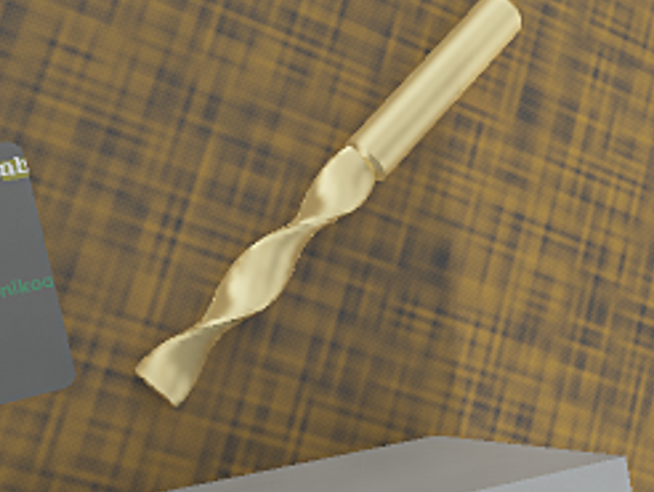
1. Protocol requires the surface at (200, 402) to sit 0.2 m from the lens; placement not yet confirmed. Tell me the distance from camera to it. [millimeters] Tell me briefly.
Looks like 240 mm.
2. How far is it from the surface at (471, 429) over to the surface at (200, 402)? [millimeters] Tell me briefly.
About 68 mm, straight-line.
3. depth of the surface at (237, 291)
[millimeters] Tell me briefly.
About 237 mm.
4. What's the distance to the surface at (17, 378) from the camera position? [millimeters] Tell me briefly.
227 mm.
